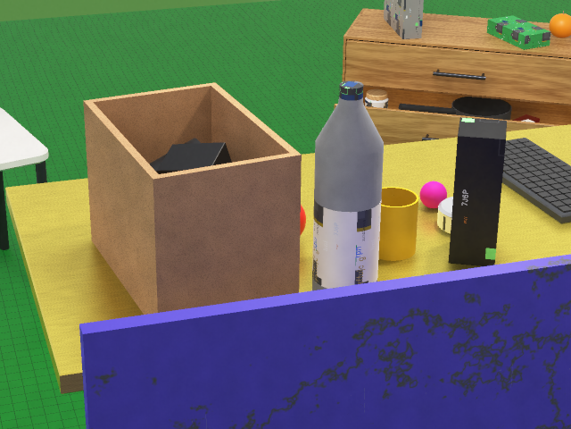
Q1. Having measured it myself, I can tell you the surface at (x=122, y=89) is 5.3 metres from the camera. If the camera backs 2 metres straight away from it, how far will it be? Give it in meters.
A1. 7.3

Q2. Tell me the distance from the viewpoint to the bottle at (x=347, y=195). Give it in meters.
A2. 1.64

